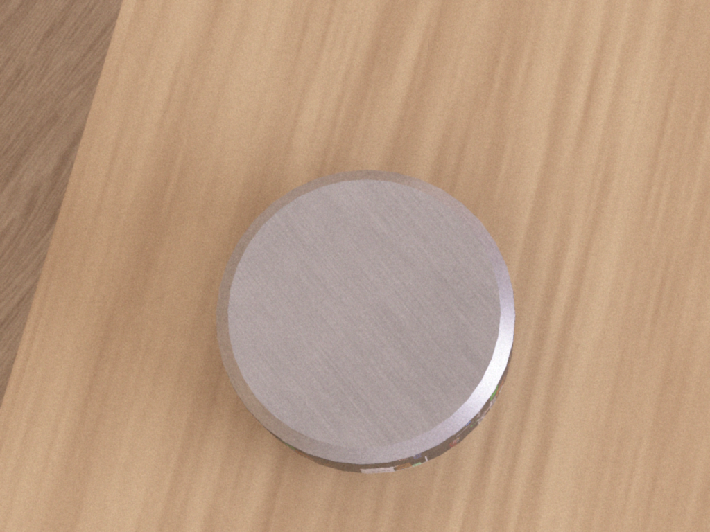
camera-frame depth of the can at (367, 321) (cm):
47.3
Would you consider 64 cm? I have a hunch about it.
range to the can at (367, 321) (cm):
47.3
